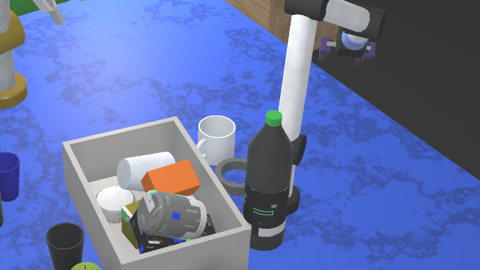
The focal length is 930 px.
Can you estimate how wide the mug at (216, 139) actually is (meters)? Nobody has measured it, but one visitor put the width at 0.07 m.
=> 0.08 m
